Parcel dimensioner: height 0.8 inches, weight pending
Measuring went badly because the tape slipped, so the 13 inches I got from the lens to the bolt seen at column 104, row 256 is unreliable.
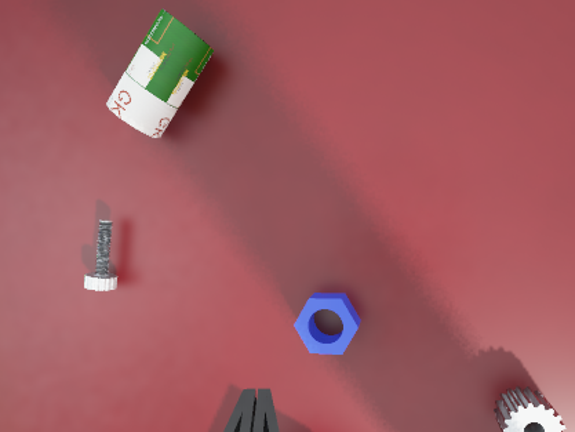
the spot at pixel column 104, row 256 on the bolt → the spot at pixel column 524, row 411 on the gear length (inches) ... 10.3
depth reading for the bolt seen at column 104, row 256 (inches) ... 10.6
